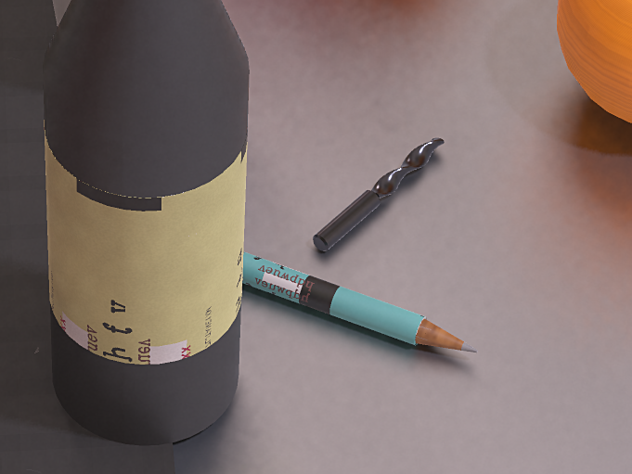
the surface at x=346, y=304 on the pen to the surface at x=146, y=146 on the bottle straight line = 16cm
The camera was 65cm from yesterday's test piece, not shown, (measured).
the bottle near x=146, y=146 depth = 92cm
